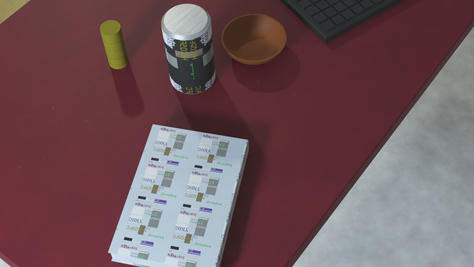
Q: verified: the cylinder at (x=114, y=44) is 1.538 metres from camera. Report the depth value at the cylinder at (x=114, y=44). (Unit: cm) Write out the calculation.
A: Depth ≈ 153.8 cm (your figure)
Answer: 153.8 cm
